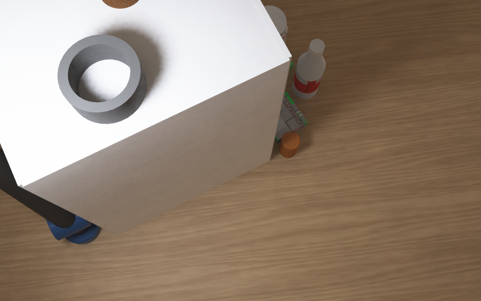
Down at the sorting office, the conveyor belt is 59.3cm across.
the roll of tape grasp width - 9.9cm
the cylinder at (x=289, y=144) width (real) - 4cm
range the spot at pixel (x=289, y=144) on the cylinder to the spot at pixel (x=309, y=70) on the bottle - 16.4cm
